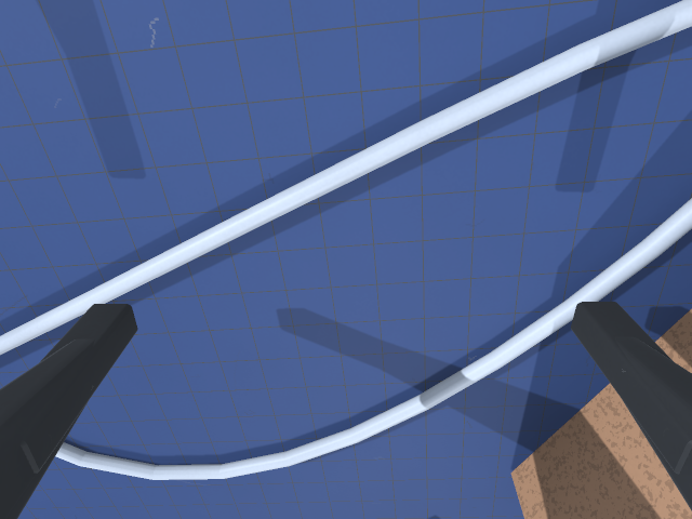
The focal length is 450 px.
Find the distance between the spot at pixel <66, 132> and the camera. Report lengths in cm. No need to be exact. 11
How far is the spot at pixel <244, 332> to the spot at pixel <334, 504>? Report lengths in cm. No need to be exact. 9
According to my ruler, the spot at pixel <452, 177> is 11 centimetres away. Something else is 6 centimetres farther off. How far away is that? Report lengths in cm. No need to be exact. 17
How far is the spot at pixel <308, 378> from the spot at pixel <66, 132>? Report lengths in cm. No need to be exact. 10
